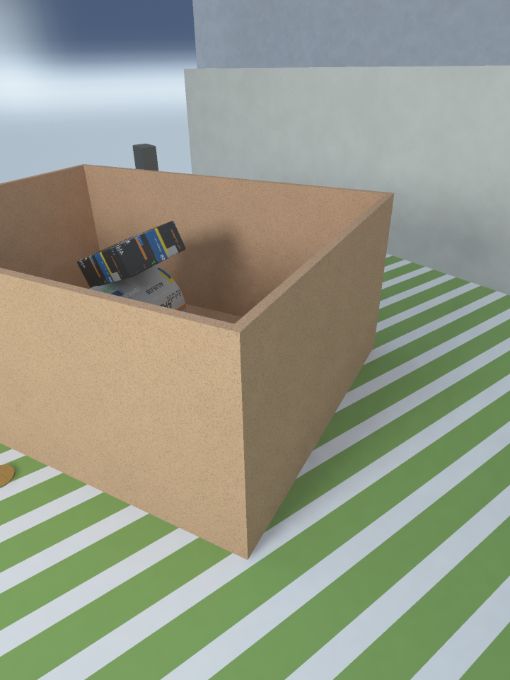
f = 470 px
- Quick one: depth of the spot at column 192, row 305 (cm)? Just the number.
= 62.8
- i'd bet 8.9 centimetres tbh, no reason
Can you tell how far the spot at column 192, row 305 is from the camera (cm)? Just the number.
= 62.8
